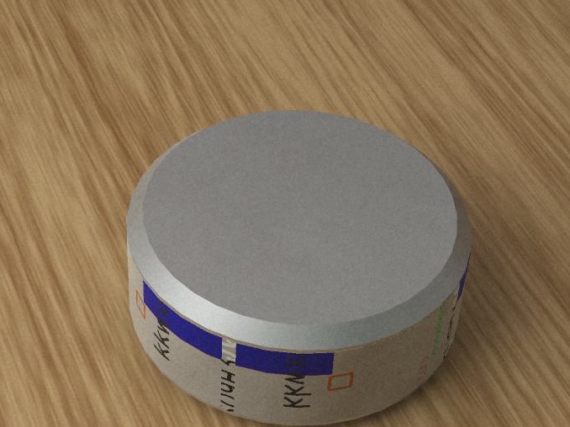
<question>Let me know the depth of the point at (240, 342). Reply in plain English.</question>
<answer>The distance from the camera to the point at (240, 342) is 32.9 cm.</answer>
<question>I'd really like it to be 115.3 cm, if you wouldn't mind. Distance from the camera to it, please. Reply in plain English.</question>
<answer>The point at (240, 342) sits 32.9 cm from the camera.</answer>
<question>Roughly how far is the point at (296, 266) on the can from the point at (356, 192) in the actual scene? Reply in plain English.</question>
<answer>The segment joining the point at (296, 266) on the can and the point at (356, 192) has a length of 3.1 cm.</answer>
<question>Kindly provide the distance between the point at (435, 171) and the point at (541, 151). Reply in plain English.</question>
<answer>Measured point to point, the point at (435, 171) and the point at (541, 151) are 7.3 cm apart.</answer>
